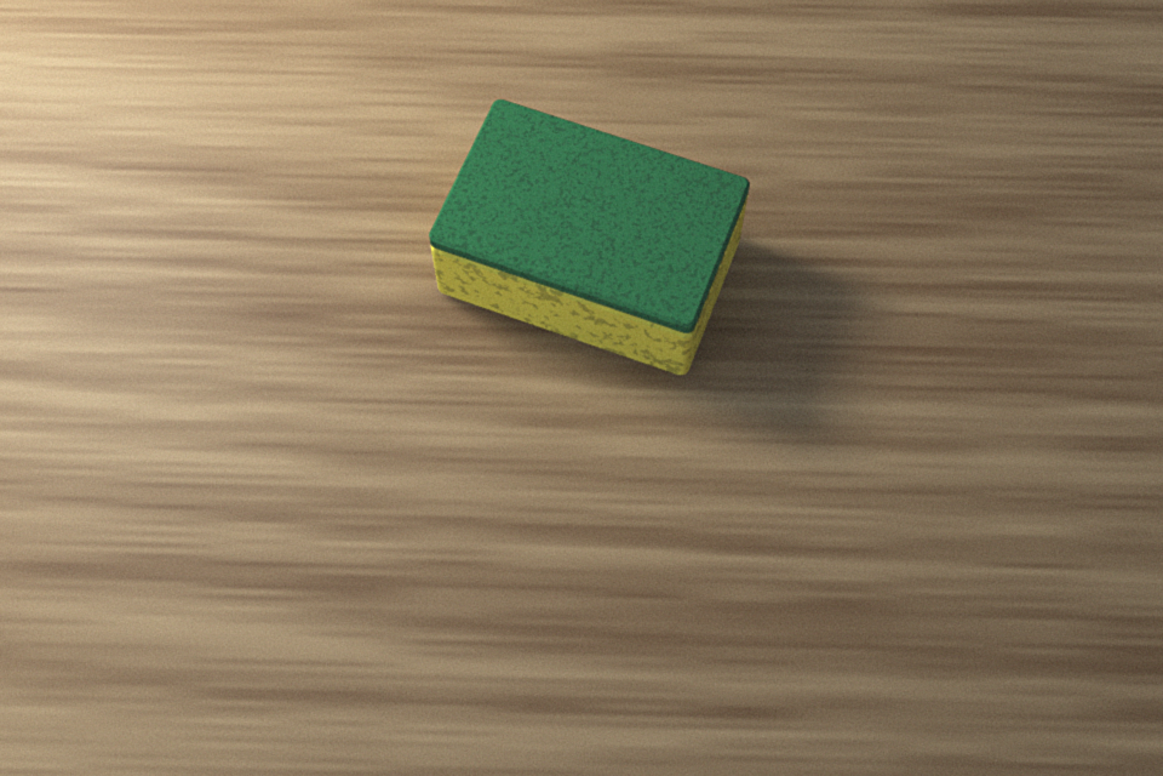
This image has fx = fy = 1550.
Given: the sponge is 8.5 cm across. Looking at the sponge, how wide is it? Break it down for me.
Actual span = 8.5 cm (as stated)
So the width is 8.5 cm.
